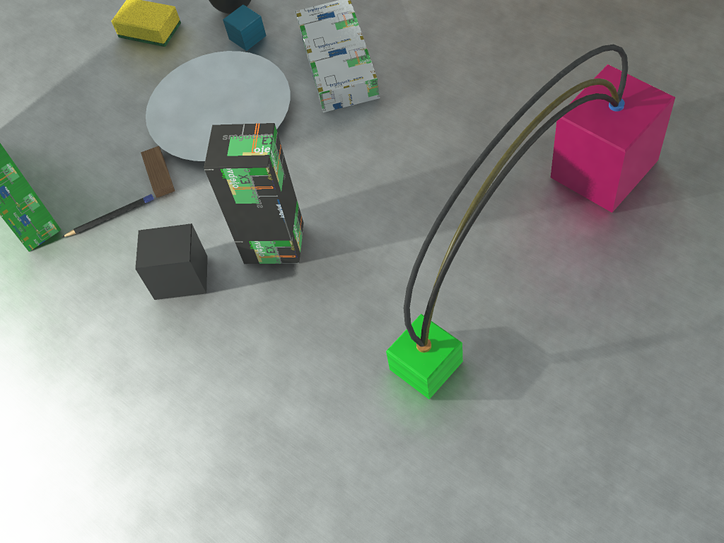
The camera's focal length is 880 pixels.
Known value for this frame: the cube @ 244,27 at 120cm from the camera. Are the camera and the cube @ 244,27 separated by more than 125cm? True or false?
False.

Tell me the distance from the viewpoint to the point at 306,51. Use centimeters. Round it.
118cm.

